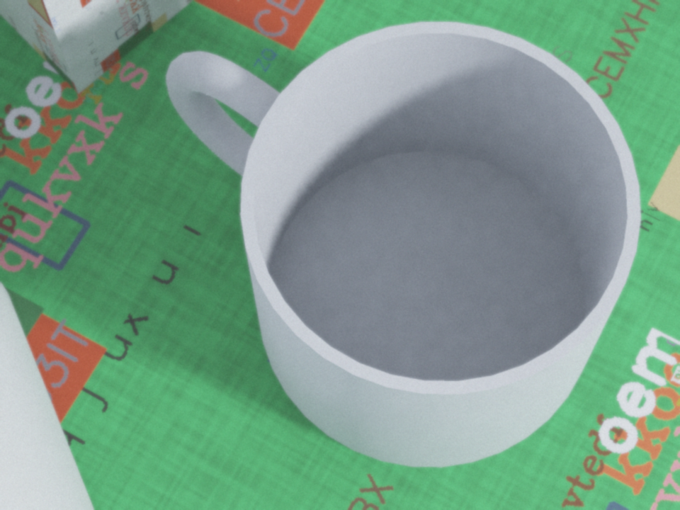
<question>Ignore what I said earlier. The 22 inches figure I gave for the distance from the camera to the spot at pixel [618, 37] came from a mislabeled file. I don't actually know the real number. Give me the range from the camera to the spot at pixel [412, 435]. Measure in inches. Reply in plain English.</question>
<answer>About 15.7 inches.</answer>
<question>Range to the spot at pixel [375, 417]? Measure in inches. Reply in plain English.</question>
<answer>About 15.4 inches.</answer>
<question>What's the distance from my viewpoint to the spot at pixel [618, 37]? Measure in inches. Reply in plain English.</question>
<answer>It's 18.7 inches away.</answer>
